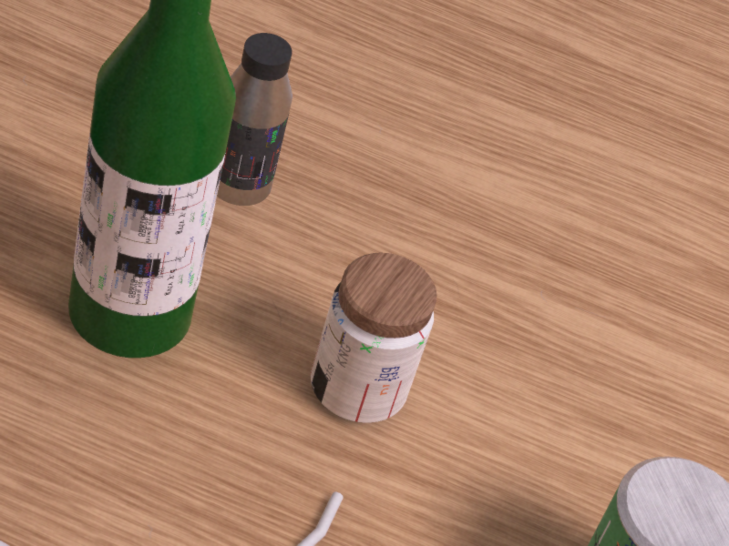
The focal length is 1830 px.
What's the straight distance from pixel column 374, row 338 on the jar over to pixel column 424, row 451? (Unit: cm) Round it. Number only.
9
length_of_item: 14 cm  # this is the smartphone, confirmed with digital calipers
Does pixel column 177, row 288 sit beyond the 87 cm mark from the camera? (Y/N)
Y
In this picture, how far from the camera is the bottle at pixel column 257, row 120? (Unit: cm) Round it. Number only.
115
